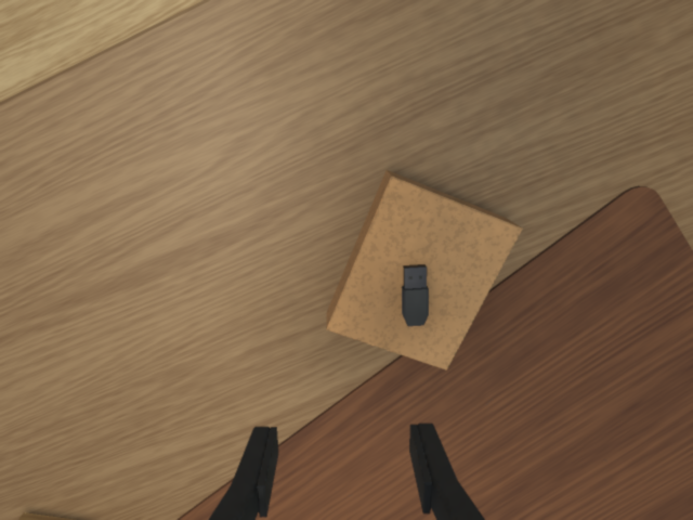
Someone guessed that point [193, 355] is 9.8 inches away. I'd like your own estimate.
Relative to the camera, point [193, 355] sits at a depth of 11.2 inches.
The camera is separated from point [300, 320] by 10.9 inches.
